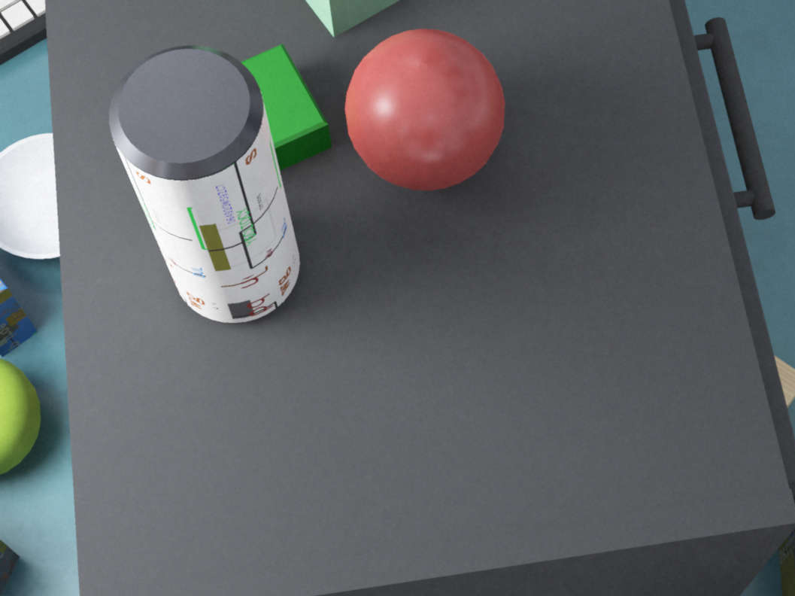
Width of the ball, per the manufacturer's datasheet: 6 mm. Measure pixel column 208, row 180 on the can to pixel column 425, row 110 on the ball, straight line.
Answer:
12 centimetres
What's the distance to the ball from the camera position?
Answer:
59 centimetres
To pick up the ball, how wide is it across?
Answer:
6 mm can't be right. It looks like about 6 centimetres.
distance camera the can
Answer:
50 centimetres
